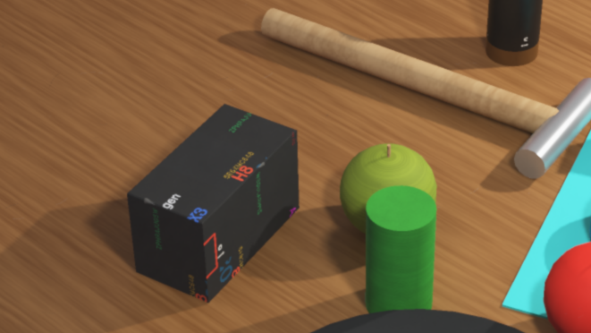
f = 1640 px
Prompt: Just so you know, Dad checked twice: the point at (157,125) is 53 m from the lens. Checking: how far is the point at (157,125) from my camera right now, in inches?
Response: It looks closer to 52.7 inches, so I'd double-check that 53 m.

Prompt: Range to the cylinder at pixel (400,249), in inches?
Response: 43.5 inches from the camera.

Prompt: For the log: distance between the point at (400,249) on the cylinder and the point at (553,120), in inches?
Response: Roughly 9.5 inches in a straight line.

